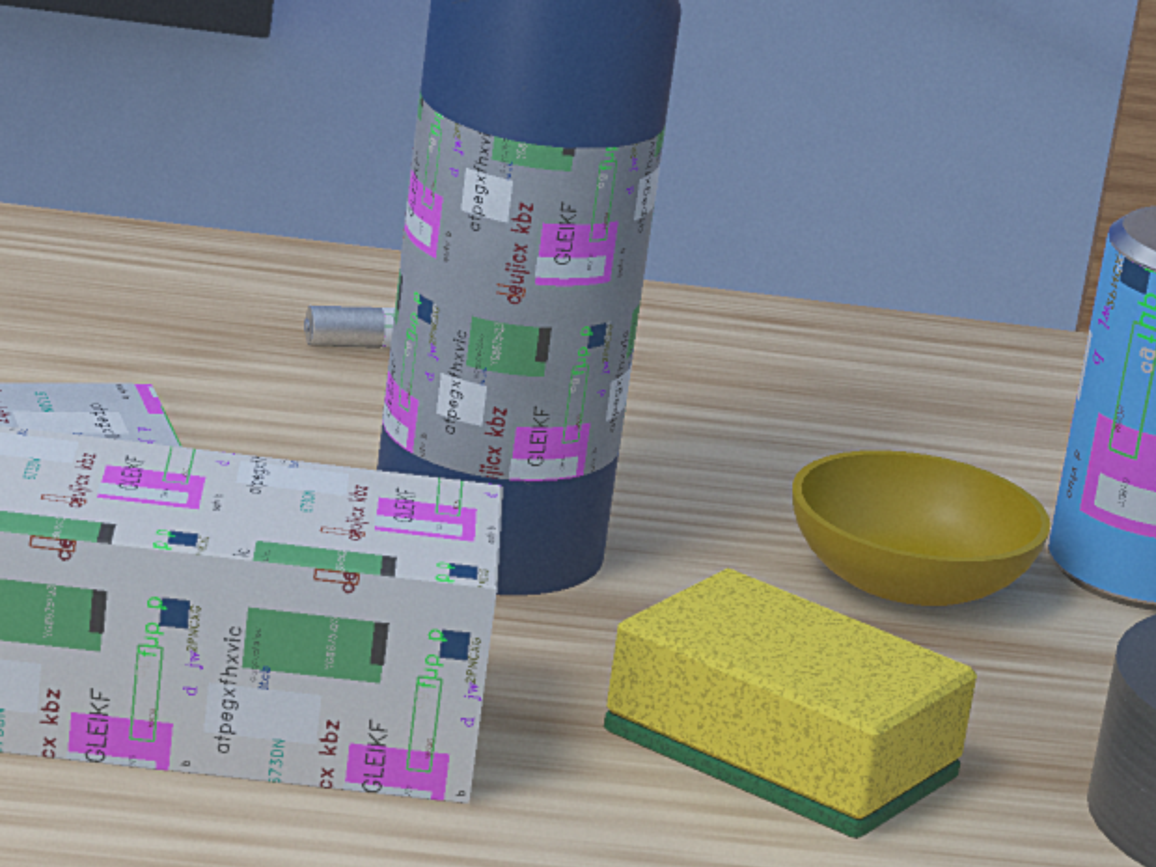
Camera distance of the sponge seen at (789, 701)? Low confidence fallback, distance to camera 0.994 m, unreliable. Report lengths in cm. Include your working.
Actual size ≈ 11.0 cm
Opposite edges: (617, 631), (957, 771)
Size in pixels = √((957 − 617)² + (771 − 631)²) = 368 px
Focal length ≈ 4080 px
Distance from the camera = focal length × actual size / size in pixels = 4080 × 11.0 / 368 = 122.0 cm
